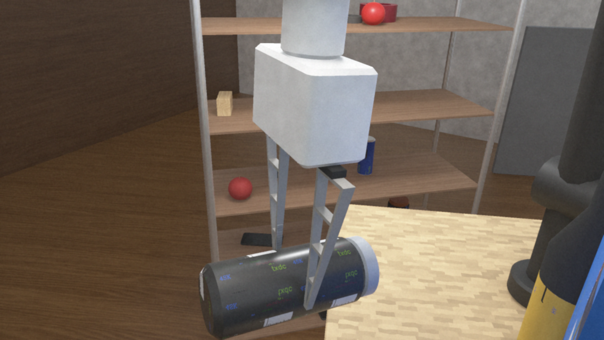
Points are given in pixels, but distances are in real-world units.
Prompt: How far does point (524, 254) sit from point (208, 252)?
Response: 1465mm.

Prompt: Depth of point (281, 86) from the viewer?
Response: 281mm.

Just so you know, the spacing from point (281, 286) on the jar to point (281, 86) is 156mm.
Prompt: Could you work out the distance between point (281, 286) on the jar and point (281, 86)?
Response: 156mm.

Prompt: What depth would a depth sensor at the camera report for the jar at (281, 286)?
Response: 334mm.

